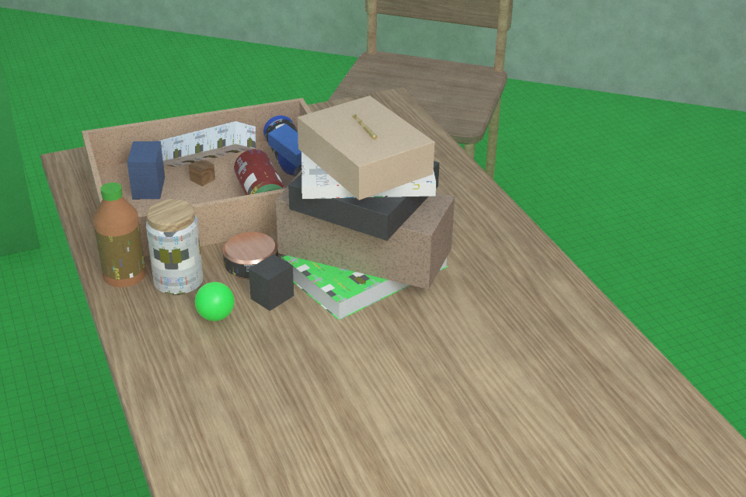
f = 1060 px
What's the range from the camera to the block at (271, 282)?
1.54 meters.
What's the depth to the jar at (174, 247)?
1.53 meters.
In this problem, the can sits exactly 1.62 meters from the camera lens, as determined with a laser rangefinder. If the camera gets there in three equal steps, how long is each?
0.54 meters.
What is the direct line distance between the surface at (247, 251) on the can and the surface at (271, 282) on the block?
0.11 meters.
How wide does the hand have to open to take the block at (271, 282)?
0.06 meters.
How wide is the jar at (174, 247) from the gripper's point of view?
0.07 meters.
